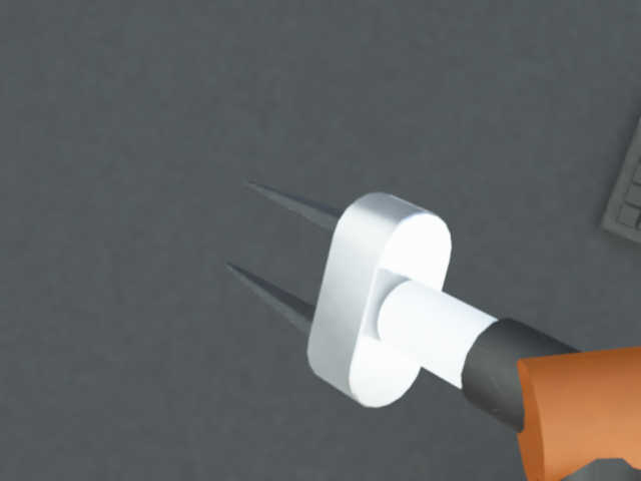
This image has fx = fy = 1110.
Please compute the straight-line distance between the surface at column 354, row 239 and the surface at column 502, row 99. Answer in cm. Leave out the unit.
42.4

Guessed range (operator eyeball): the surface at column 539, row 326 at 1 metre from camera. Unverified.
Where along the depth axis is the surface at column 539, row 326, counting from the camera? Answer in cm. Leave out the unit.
97.4

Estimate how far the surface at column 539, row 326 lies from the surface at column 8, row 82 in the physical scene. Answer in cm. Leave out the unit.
52

